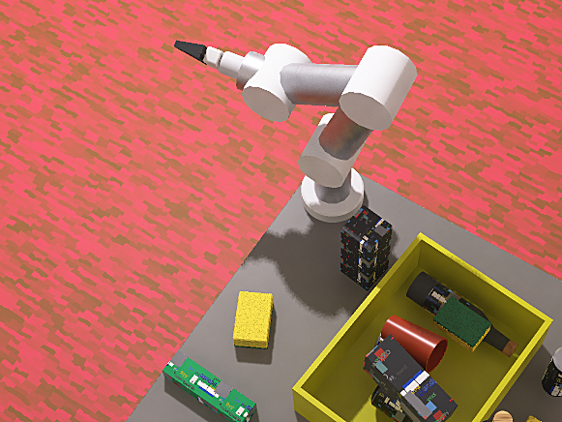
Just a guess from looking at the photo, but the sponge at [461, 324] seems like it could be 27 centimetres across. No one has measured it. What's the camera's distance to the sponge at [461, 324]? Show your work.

Actual size: about 9.2 cm
Endpoints: (441, 310), (482, 338)
Apparent size = sqrt((482 - 441)^2 + (338 - 310)^2) = 50 px
Focal length: about 1080 px
Distance from the camera = focal length * actual size / apparent size = 1080 * 9.2 / 50 = 198.7 cm
